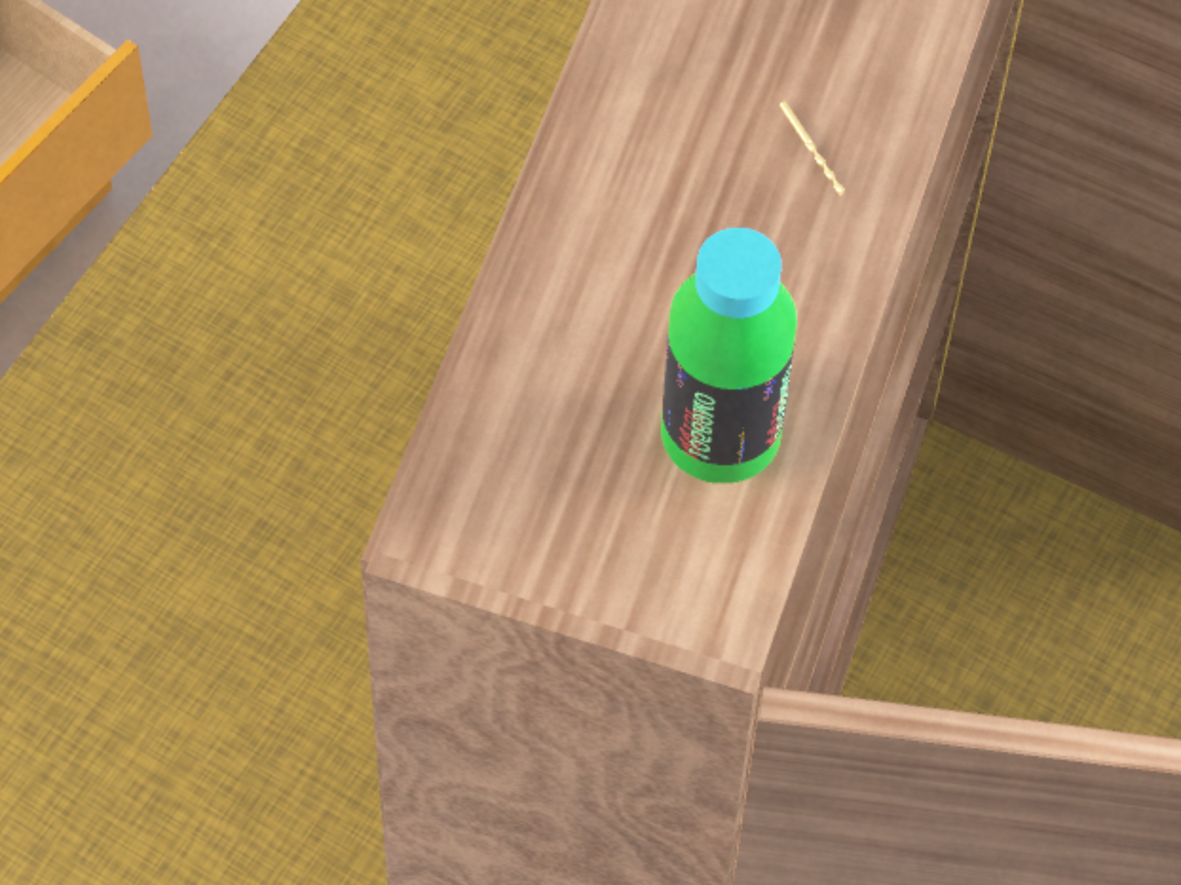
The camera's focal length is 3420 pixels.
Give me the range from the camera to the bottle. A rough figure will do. 1.2 m
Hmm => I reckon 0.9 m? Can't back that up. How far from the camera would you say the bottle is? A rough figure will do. 1.2 m
